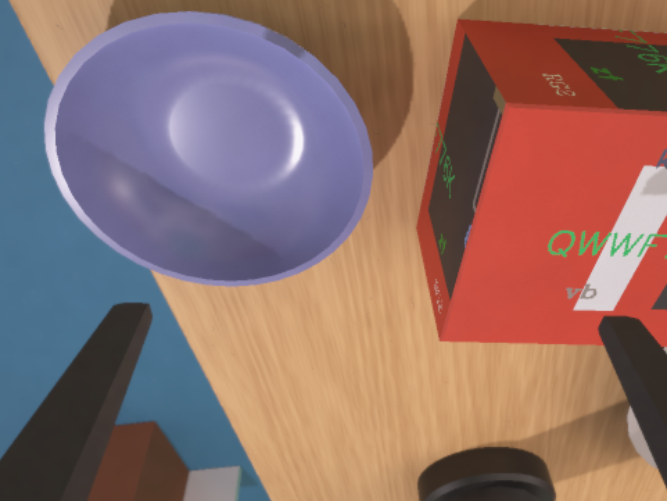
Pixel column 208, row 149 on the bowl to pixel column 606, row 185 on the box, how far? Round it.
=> 13 centimetres
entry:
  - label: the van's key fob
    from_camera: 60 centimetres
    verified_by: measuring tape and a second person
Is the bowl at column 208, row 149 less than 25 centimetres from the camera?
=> Yes
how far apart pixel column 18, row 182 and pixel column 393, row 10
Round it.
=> 118 centimetres
